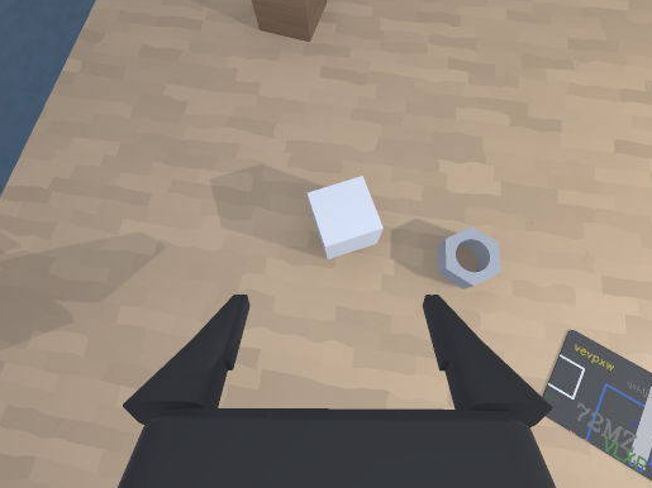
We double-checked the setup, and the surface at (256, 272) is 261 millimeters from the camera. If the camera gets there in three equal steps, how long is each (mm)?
87 millimeters

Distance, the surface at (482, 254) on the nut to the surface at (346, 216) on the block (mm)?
Approx. 115 millimeters

